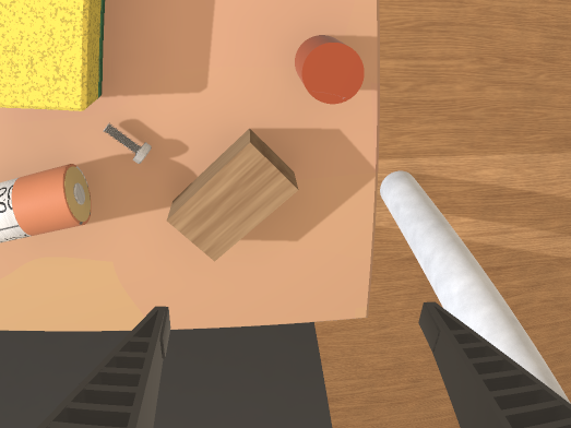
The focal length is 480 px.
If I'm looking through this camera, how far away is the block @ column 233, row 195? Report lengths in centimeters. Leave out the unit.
23.4
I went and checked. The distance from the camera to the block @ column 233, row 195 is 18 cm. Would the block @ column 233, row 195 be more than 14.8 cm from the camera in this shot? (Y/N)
Y.
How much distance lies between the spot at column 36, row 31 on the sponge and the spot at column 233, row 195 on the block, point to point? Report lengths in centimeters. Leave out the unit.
9.4
